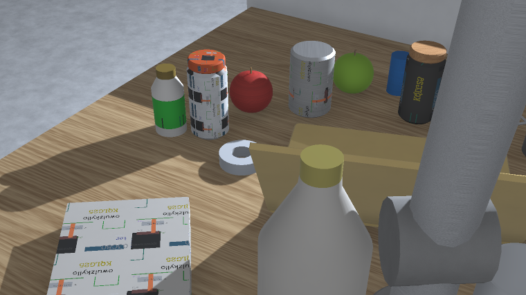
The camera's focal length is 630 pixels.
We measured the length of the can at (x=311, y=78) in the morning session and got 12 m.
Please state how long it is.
That 12 m doesn't fit this picture. I'd estimate 12 cm.
